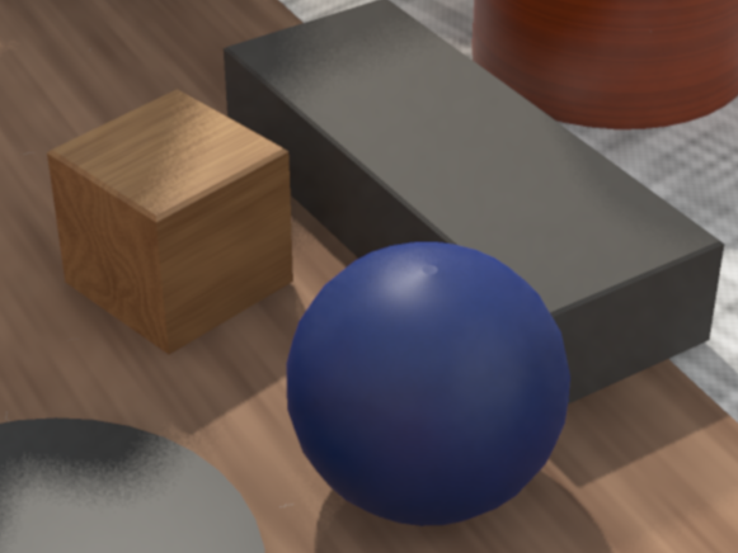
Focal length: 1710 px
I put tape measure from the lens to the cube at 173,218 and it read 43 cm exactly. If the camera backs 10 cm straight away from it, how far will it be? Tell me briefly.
That comes to 53 cm.
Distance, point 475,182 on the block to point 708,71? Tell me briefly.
It comes to 11.8 cm.
